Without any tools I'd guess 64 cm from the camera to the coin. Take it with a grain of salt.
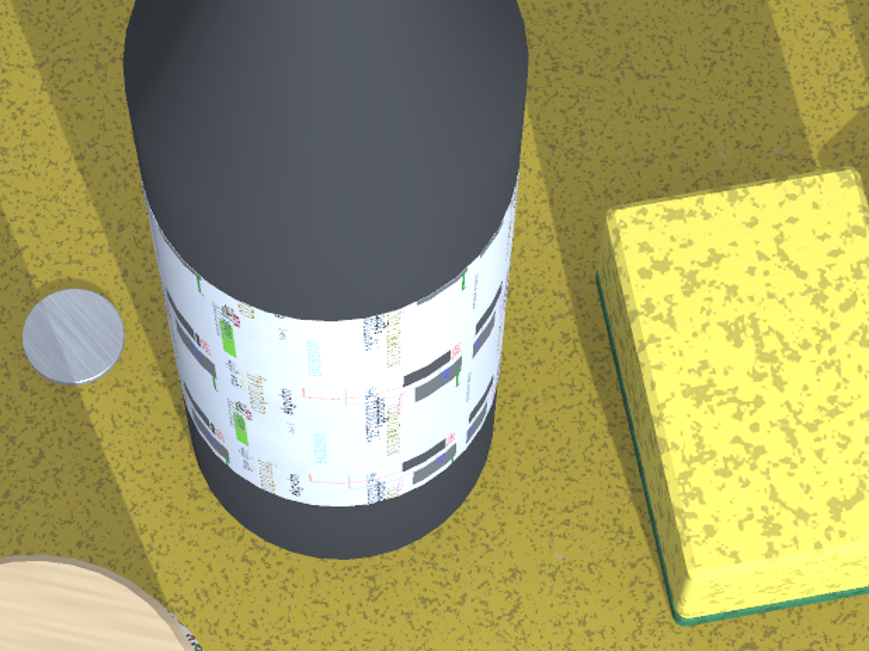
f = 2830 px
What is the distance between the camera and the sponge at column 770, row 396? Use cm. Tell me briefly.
It's 66.6 cm away.
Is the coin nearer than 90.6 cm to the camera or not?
Yes
